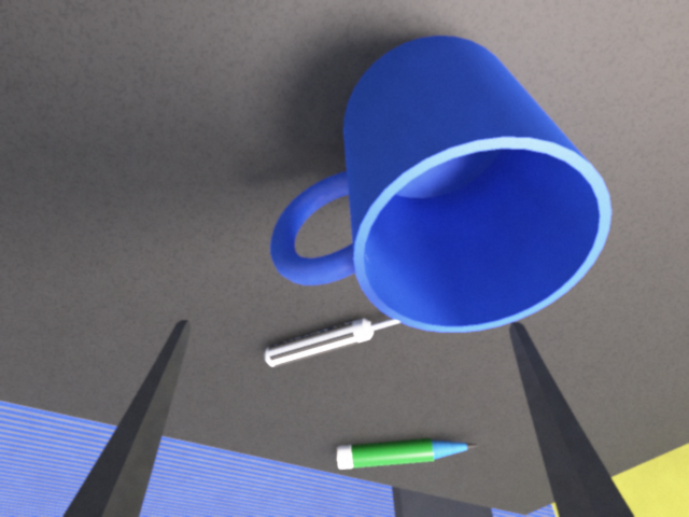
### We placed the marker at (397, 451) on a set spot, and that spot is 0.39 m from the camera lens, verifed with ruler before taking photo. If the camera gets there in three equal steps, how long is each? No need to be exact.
0.13 m

